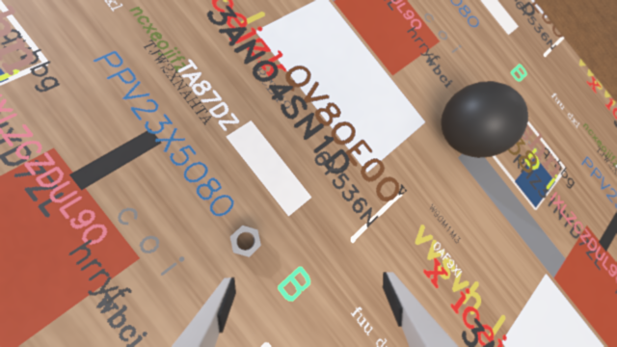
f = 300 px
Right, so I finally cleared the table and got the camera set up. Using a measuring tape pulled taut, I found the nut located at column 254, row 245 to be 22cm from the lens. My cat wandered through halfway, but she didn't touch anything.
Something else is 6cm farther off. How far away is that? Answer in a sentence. That comes to 28cm.
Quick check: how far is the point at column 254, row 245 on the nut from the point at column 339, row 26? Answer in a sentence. It comes to 22.8cm.
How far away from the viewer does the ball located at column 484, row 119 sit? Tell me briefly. 24.8cm from the camera.
